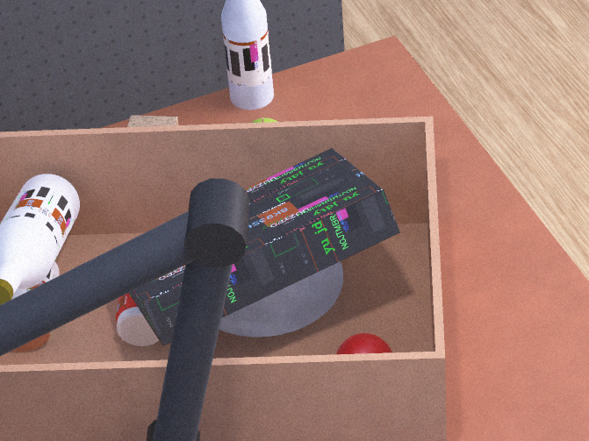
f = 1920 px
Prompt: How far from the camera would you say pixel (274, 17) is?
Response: 291 cm

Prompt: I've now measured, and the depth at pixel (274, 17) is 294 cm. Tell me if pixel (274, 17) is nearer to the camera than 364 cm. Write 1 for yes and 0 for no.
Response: 1

